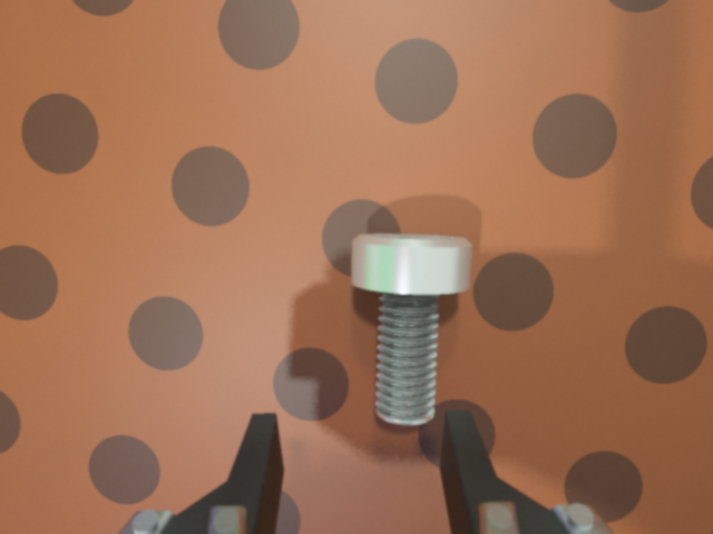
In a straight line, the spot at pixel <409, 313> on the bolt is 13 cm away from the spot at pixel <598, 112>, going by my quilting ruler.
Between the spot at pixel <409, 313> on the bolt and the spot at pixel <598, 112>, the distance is 13 cm.
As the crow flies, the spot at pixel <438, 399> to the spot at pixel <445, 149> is 12 cm.
